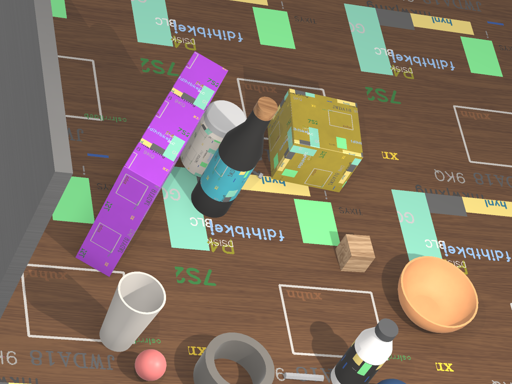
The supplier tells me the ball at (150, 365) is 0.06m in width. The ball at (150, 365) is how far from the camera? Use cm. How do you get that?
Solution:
Actual span = 6.0 cm (from the question)
Edges: (139, 376), (161, 354)
Span in pixels = √((161 - 139)² + (376 - 354)²) = 31 px
Focal length ≈ 1840 px
Depth = focal length × actual span / span in pixels = 1840 × 6.0 / 31 = 356.1 cm
